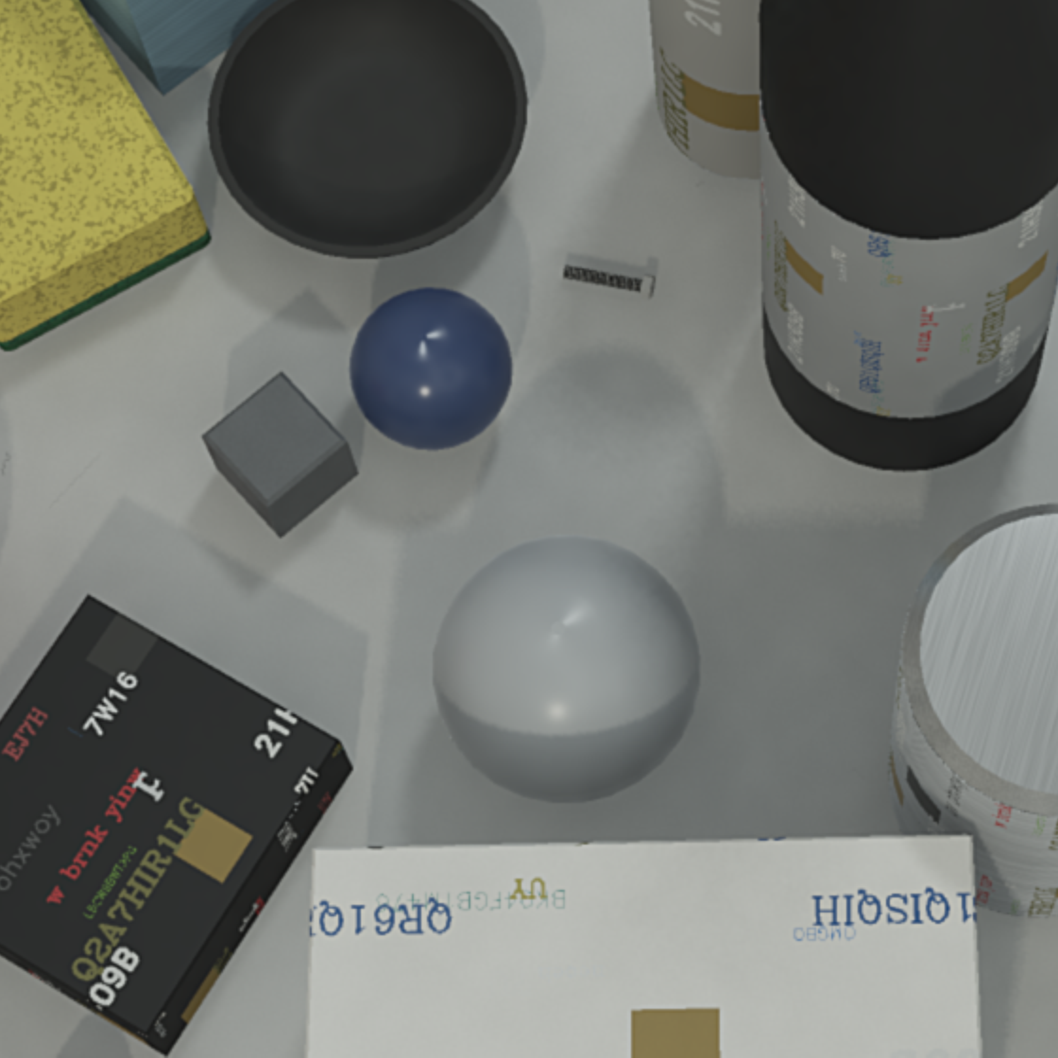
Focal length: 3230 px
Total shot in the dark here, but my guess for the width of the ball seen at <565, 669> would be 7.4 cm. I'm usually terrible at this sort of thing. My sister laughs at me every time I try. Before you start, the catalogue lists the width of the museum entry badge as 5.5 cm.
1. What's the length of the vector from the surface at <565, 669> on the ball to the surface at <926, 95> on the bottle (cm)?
18.2
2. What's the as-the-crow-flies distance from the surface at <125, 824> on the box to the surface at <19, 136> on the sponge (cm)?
19.1
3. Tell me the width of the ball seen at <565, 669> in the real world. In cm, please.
6.5
